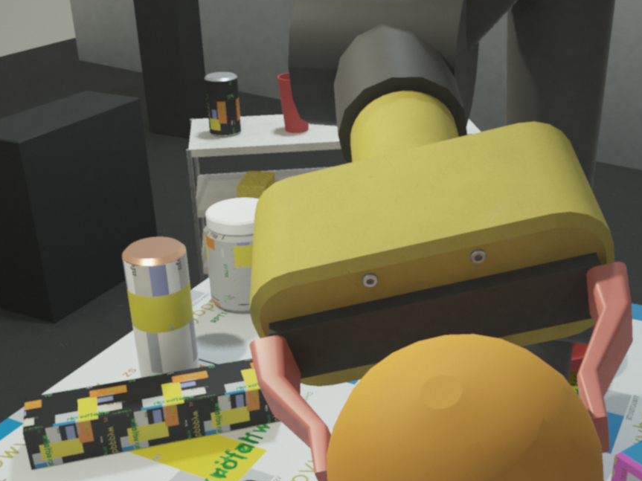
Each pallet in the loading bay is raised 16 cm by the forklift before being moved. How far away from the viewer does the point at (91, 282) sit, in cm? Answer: ~253.9 cm
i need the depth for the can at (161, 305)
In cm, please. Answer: ~71.6 cm
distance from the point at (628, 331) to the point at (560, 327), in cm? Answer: ~3.5 cm
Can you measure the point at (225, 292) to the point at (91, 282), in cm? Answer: ~176.3 cm
